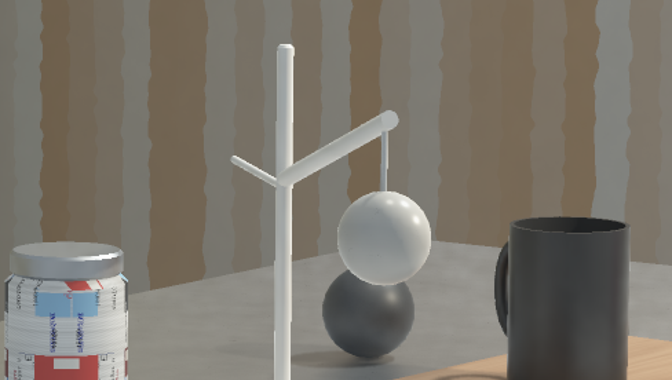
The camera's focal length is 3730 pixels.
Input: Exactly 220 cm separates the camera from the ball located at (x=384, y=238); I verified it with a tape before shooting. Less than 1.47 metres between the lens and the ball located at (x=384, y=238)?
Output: No.
